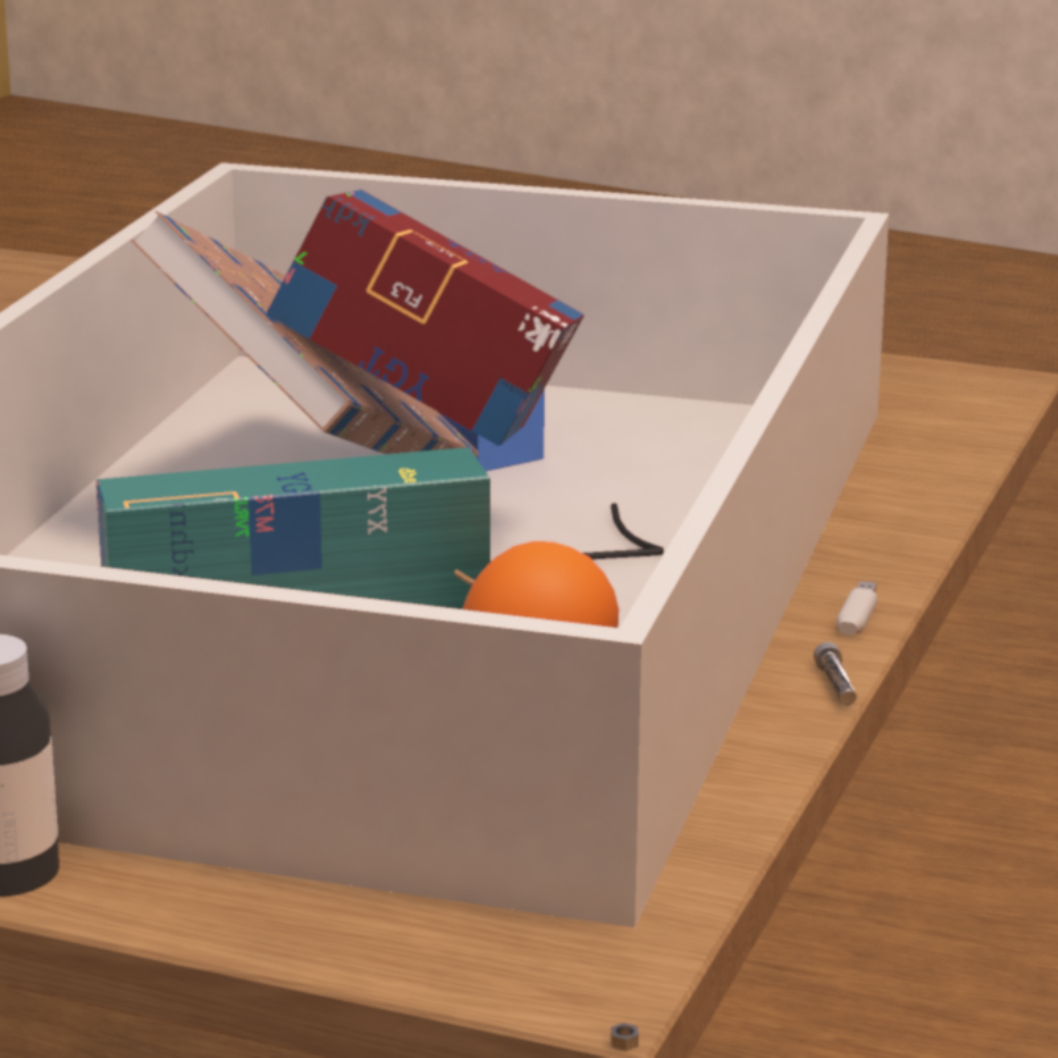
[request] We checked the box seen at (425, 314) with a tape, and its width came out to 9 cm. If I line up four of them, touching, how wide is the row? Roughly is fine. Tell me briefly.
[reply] That would be 36 cm.
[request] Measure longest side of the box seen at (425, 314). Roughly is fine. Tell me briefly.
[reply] 15 cm end to end.
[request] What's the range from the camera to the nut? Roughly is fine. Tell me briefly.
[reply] The depth is 113 cm.
